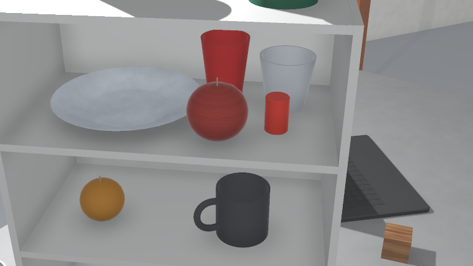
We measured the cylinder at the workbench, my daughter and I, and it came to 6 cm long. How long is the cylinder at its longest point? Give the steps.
Physical span ≈ 6.0 cm, as given
There's nothing to calculate: the length is 6.0 cm.
